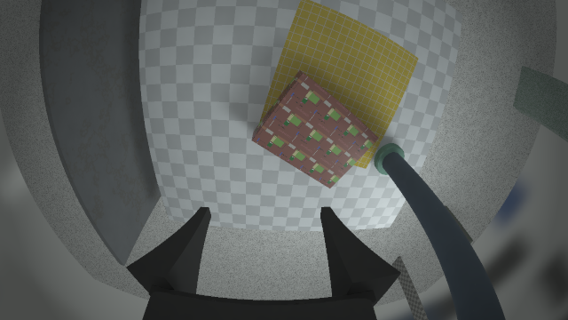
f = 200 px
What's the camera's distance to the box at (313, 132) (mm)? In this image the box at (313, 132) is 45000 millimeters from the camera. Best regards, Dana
45000 millimeters can't be right. It looks like about 406 millimeters.
